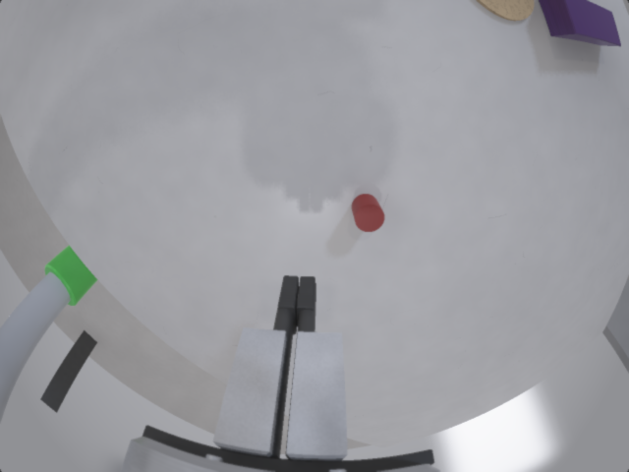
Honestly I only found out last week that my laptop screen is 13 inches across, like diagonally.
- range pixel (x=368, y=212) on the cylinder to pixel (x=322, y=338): 4 inches
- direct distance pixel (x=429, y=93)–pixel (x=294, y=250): 7 inches
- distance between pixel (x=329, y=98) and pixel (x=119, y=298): 14 inches
